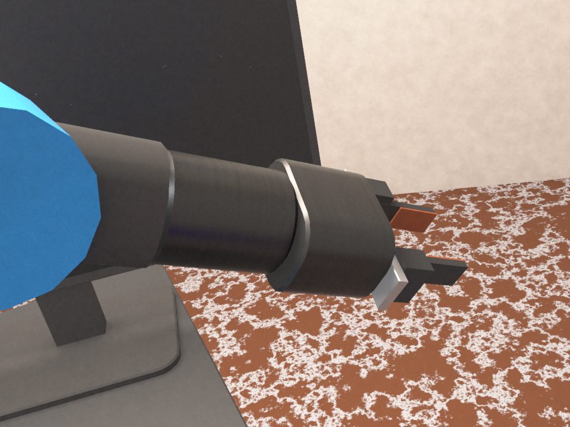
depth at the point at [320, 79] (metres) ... 2.52
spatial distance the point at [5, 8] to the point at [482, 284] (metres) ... 1.803
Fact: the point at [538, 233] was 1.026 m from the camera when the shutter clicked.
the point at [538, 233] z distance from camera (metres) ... 1.026
